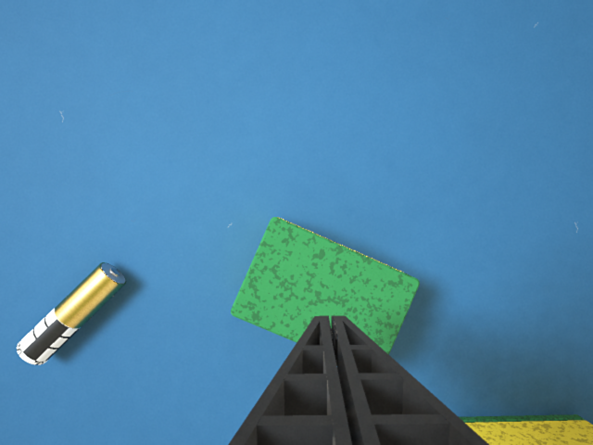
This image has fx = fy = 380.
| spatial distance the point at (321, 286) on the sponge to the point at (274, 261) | 3 cm |
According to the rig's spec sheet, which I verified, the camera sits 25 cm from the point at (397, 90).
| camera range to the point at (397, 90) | 25 cm |
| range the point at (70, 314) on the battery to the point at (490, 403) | 28 cm |
